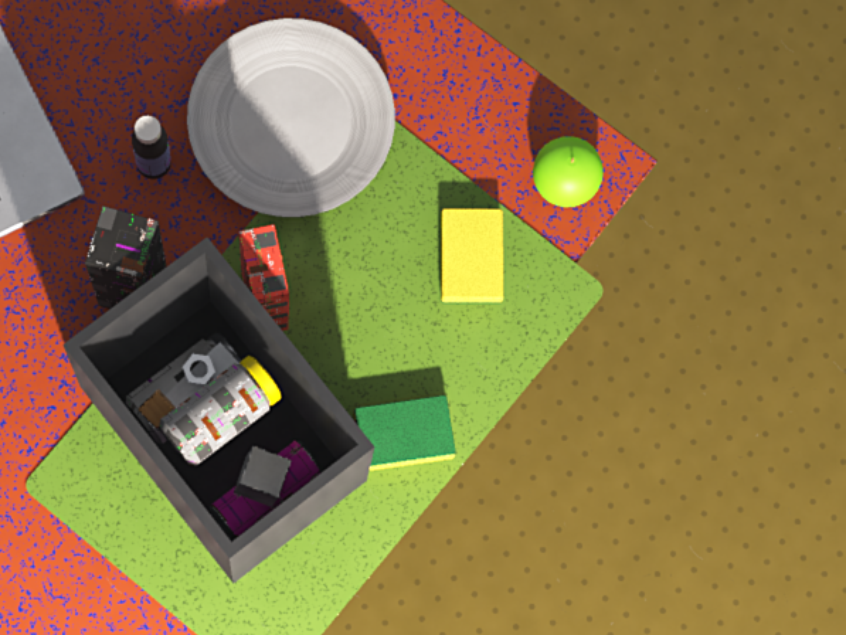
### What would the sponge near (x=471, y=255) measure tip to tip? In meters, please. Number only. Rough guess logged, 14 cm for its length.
0.12

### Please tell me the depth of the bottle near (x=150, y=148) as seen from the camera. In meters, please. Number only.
2.62

